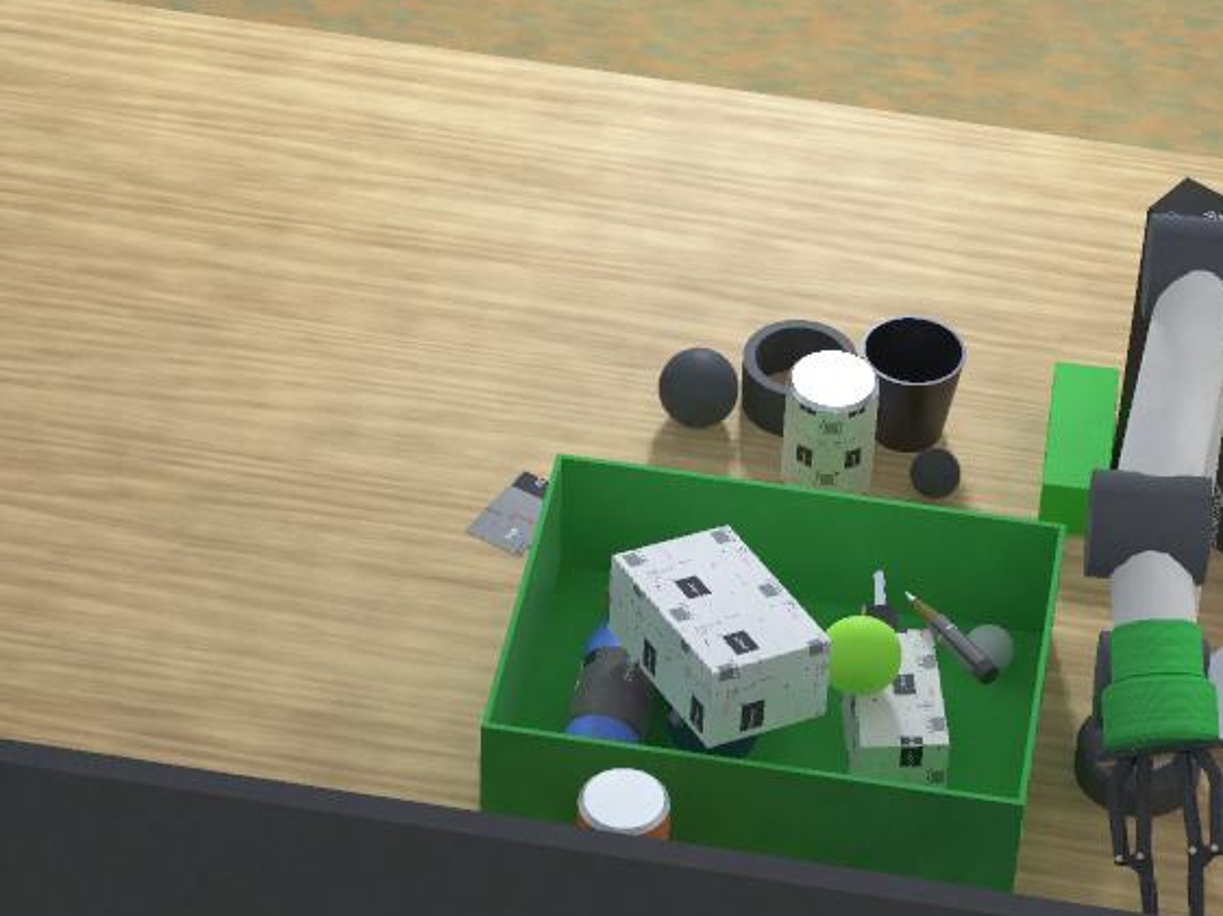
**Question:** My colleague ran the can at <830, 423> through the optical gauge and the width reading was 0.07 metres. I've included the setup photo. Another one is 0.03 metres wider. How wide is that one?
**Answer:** 0.1 metres

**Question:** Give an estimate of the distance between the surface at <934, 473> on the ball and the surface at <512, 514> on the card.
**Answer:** 0.34 metres

